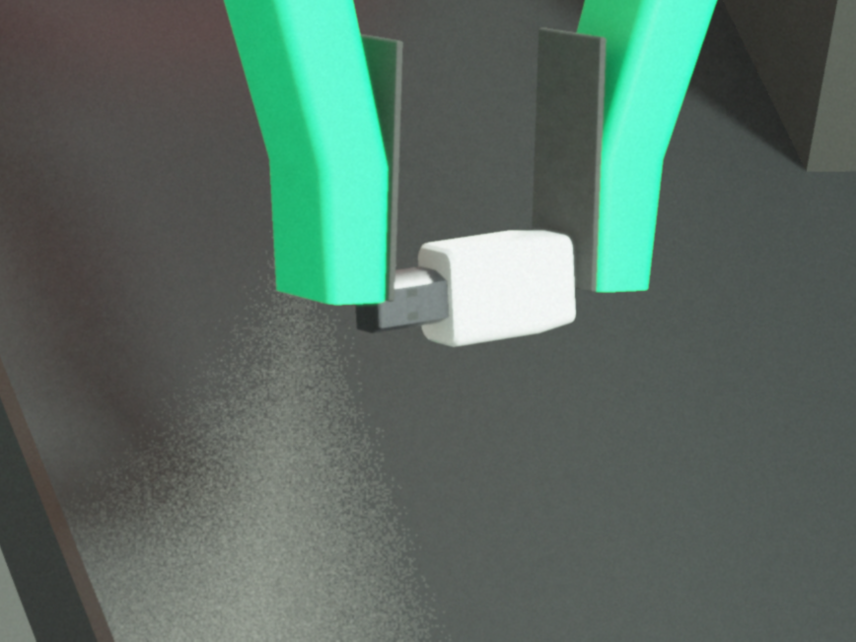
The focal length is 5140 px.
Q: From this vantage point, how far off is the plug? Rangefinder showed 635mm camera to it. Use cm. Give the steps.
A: Depth ≈ 63.5 cm, as given
Answer: 63.5 cm
